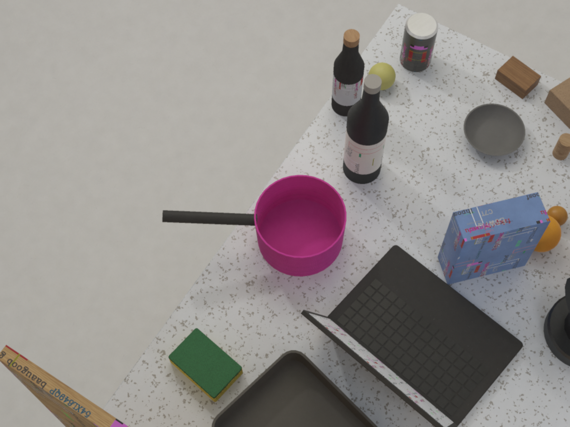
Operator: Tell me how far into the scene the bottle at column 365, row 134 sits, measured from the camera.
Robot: ~163 cm
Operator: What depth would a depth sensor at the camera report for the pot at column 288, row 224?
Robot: ~175 cm
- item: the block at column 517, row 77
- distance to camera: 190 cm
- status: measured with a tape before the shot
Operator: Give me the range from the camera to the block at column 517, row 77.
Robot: 190 cm
